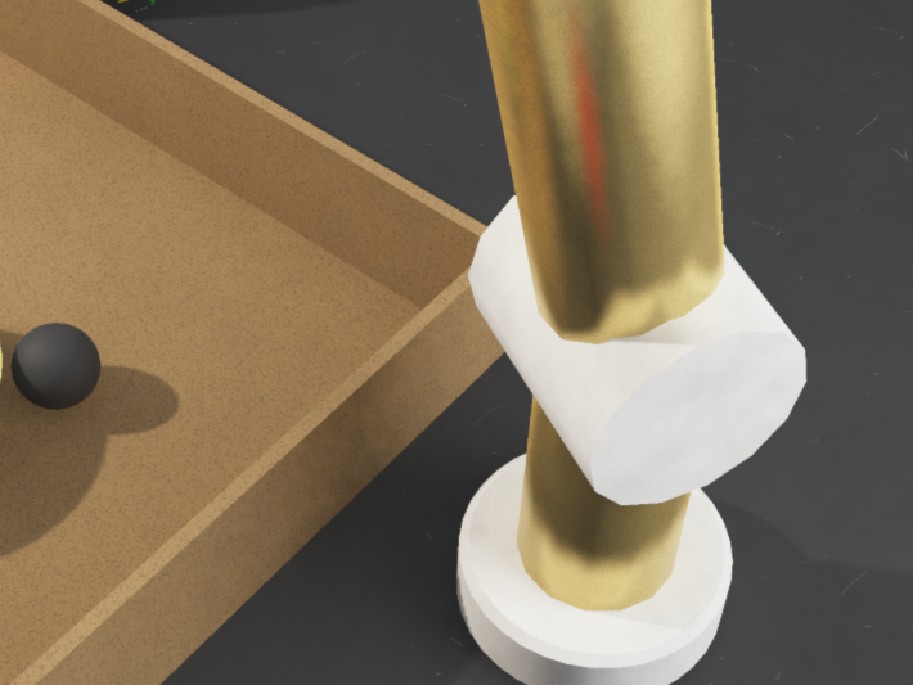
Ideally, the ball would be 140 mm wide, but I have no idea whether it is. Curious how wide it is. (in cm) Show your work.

Distance ≈ 84.4 cm
Edge pixels: (12, 366), (99, 366)
Span in the image = 99 - 12 = 87 px
Focal length ≈ 1870 px
Actual span = distance * span in the image / focal length = 84.4 * 87 / 1870 = 3.9 cm
